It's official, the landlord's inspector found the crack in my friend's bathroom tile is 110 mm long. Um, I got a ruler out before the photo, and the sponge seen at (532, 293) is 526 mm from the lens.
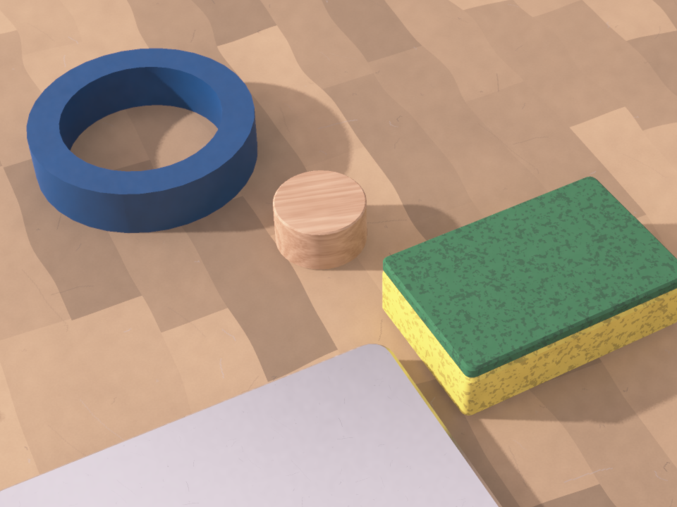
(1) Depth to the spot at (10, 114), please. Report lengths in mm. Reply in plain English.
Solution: That's 658 mm.
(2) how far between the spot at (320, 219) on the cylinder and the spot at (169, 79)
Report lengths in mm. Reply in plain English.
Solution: I get 130 mm.
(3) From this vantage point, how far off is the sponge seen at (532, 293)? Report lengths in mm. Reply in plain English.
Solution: 526 mm from the camera.
